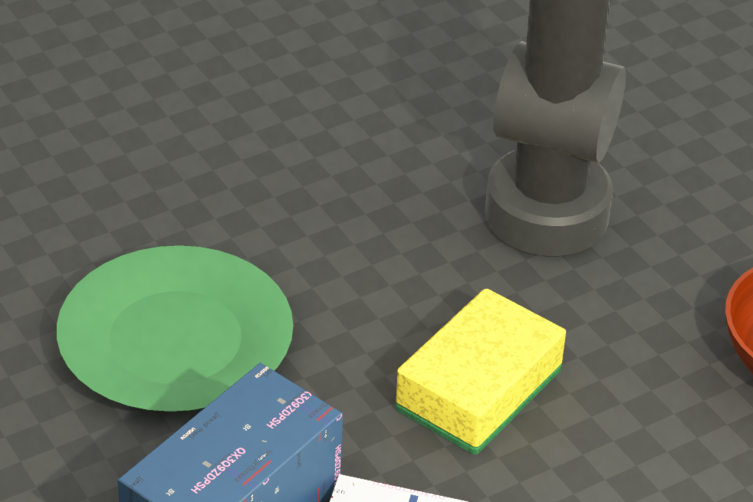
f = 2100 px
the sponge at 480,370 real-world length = 10 centimetres
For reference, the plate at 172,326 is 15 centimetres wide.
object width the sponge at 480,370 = 7 centimetres
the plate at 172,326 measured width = 15 centimetres
